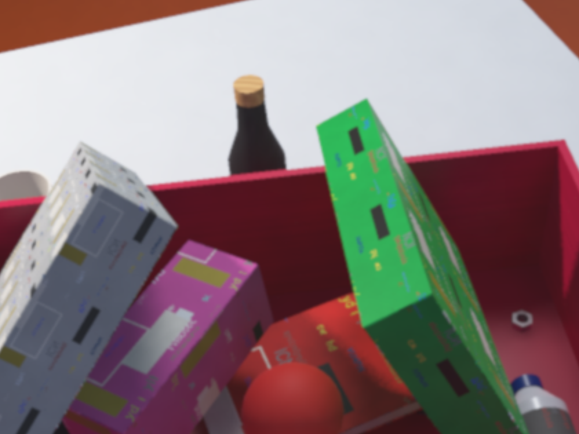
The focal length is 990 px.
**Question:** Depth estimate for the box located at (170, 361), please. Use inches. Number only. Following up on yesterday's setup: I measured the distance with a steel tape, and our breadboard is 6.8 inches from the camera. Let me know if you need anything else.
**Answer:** 30.6

